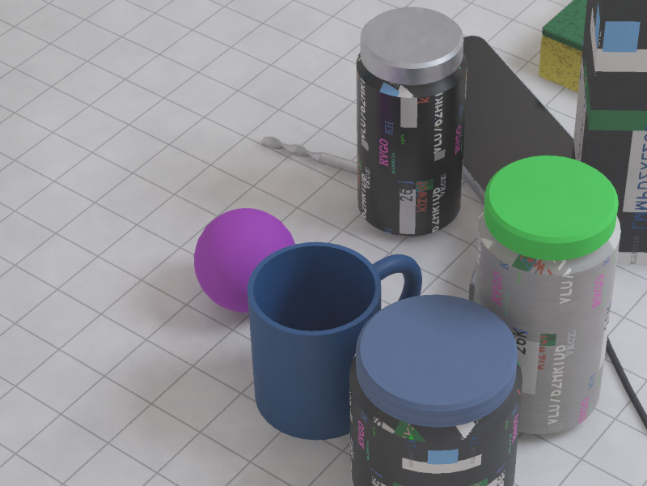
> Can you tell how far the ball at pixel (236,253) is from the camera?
I'd say 37 inches.
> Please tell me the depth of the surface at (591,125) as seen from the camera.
It's roughly 37 inches from the lens.
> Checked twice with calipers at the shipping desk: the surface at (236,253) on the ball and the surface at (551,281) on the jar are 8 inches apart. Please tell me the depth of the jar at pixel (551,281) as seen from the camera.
The camera is 34 inches from the jar at pixel (551,281).
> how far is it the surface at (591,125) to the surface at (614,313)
5 inches
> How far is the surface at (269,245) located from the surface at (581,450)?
I get 8 inches.
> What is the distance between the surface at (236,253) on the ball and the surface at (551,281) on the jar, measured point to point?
I get 8 inches.
